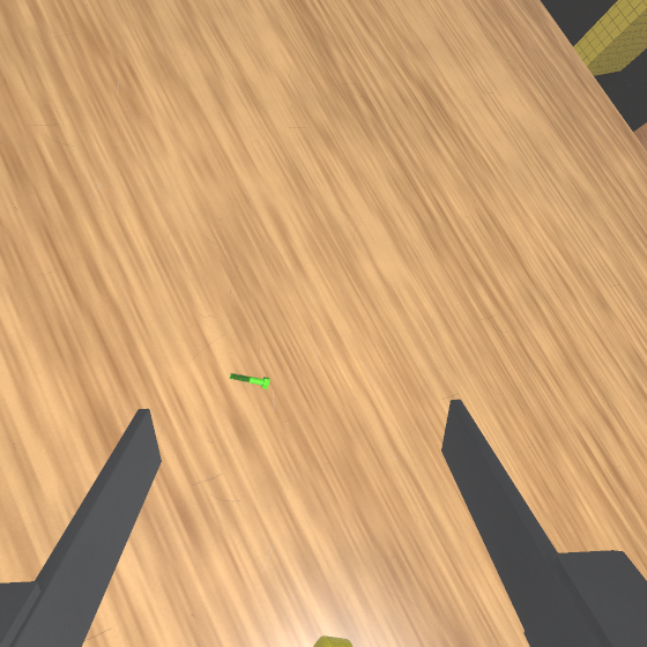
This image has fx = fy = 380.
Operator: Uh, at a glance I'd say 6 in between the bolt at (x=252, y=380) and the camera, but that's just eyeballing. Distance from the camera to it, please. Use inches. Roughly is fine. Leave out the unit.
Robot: 7
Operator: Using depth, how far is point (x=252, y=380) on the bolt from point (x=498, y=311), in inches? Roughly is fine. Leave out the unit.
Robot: 6
